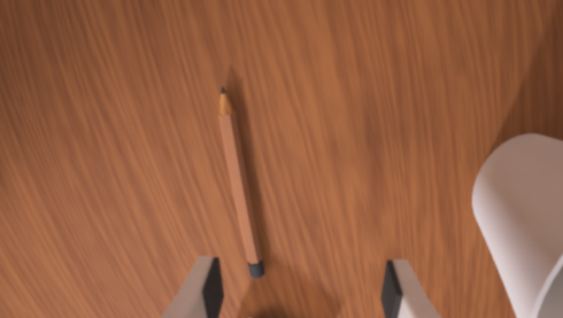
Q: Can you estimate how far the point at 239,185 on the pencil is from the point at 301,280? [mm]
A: around 68 mm
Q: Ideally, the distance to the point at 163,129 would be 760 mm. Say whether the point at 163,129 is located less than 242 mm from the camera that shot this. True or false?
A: true
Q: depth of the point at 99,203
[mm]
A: around 190 mm
